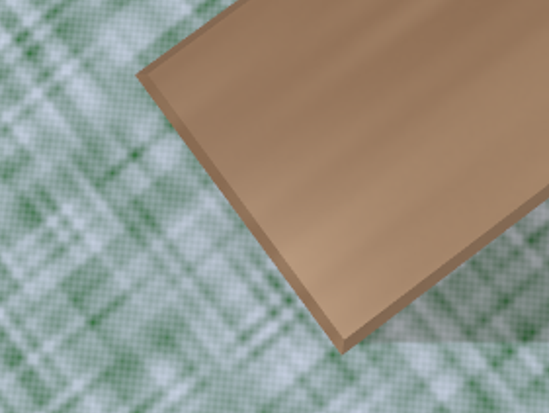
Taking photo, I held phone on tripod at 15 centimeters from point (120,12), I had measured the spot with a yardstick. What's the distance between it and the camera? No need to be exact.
The camera is 15 centimeters from point (120,12).
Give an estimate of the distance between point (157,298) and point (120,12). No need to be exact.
Straight line: 4 centimeters.
